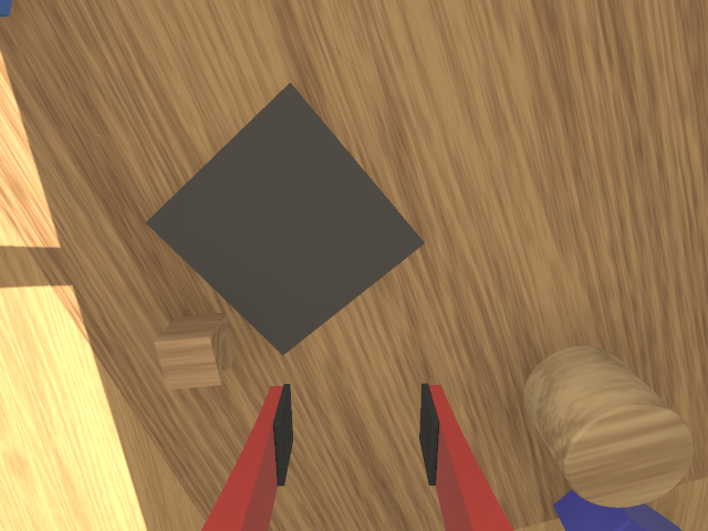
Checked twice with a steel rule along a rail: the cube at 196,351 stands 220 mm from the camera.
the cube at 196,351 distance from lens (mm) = 220
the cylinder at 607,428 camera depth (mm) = 201
